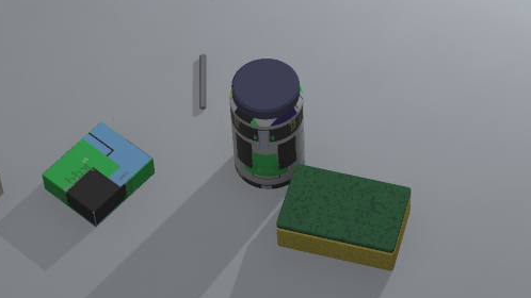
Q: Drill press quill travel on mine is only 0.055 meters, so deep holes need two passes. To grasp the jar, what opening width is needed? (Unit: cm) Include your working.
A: Depth ≈ 187.5 cm
Opposite edges: (231, 126), (302, 121)
Size in pixels = √((302 − 231)² + (126 − 121)²) = 71 px
Focal length ≈ 2010 px
Real size = depth × size in pixels / focal length = 187.5 × 71 / 2010 = 6.6 cm
